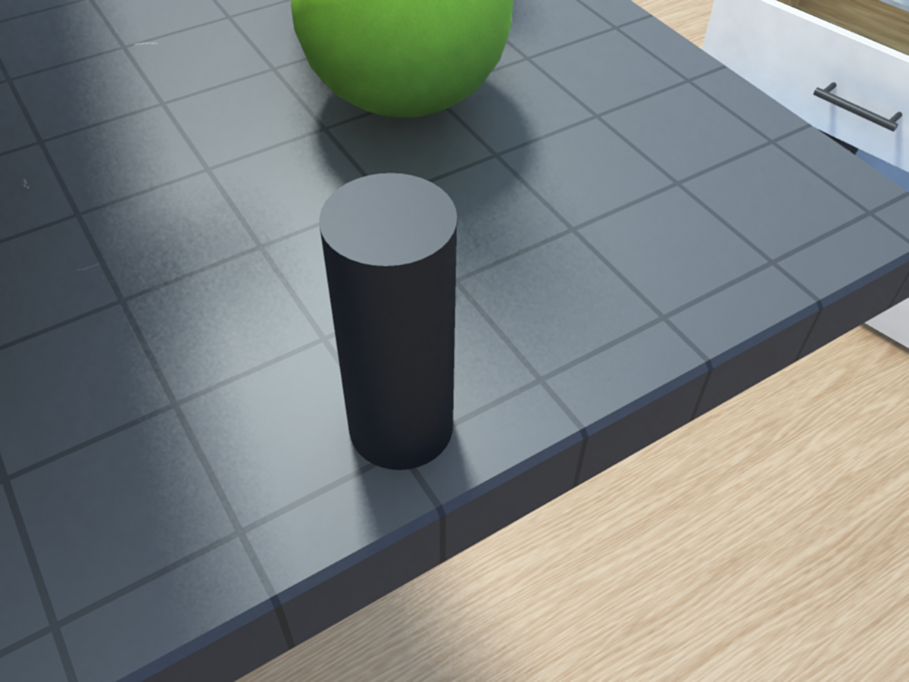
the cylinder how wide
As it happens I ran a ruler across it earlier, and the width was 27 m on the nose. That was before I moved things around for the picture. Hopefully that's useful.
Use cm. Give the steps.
27 m can't be right, so I'll go by the picture.
Distance ~ 19.2 cm
Endpoints: (333, 321), (454, 321)
Size in pixels = 454 - 333 = 121 px
Focal length ~ 870 px
Physical size = distance * size in pixels / focal length = 19.2 * 121 / 870 = 2.7 cm
